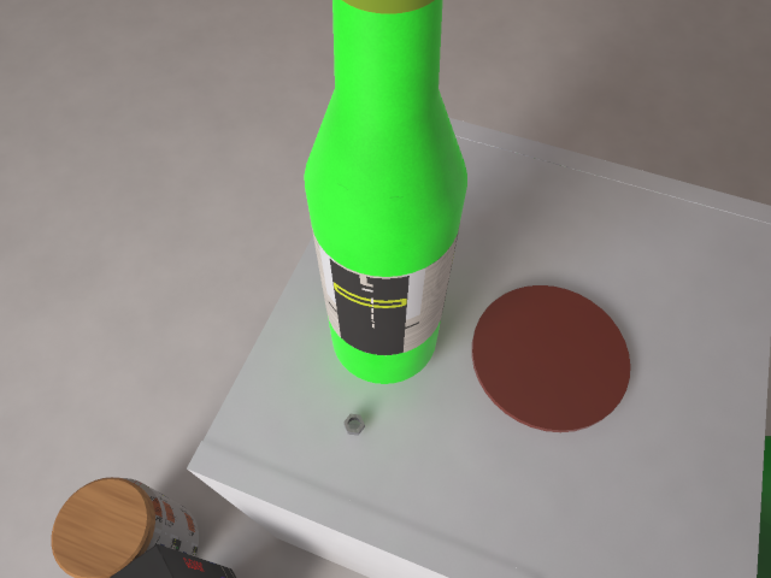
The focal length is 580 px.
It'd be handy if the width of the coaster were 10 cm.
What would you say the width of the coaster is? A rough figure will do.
approx. 9 cm
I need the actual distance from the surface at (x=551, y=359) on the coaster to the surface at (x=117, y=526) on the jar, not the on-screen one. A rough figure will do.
approx. 34 cm
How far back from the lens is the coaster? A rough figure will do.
approx. 32 cm
